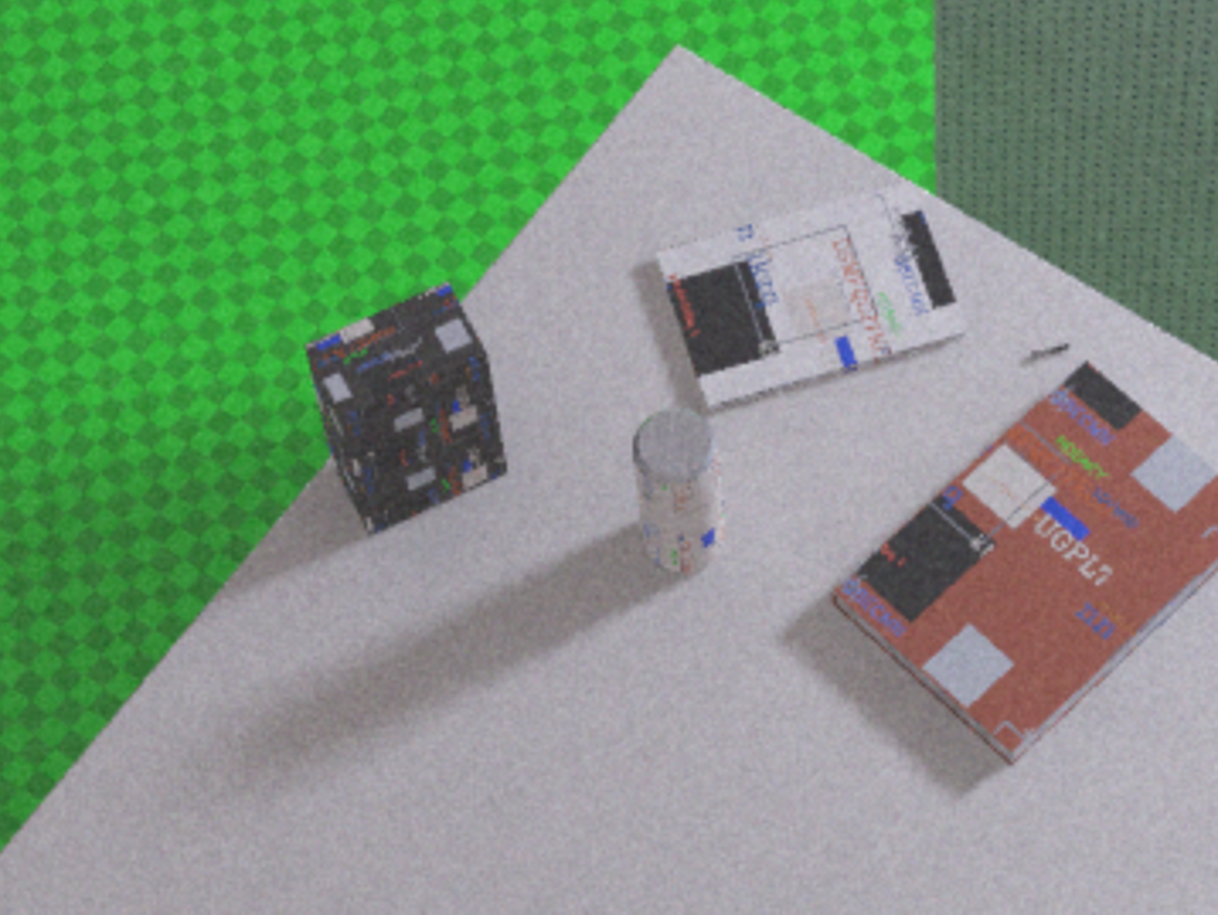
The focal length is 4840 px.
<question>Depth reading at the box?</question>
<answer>I'd estimate 3.01 m.</answer>
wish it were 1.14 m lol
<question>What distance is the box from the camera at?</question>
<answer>3.01 m.</answer>
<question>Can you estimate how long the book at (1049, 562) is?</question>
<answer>I'd say 0.23 m.</answer>
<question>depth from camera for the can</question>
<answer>I'd estimate 3.01 m.</answer>
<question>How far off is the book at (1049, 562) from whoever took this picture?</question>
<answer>Roughly 3.09 m from the viewpoint.</answer>
